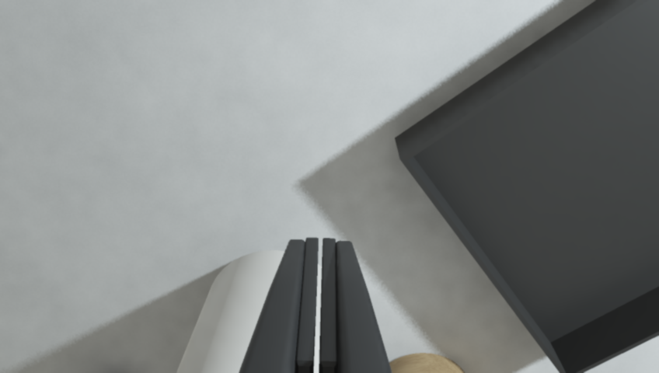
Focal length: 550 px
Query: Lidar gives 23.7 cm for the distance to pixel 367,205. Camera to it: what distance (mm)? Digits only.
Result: 237
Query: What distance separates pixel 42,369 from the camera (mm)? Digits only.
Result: 279
